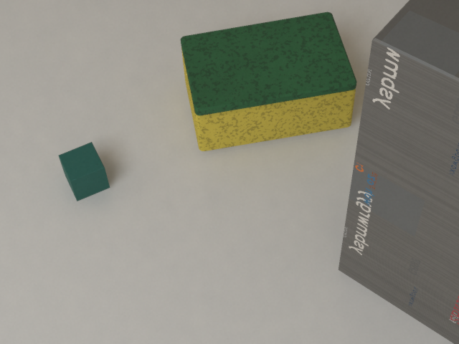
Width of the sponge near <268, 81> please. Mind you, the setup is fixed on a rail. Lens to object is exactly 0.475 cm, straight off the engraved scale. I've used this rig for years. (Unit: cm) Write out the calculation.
0.475 cm can't be right, so I'll go by the picture.
Depth ~ 47.5 cm
Edges: (188, 94), (350, 67)
Apparent size = sqrt((350 - 188)**2 + (94 - 67)**2) = 164 px
Focal length ~ 840 px
Actual size = depth * apparent size / focal length = 47.5 * 164 / 840 = 9.3 cm
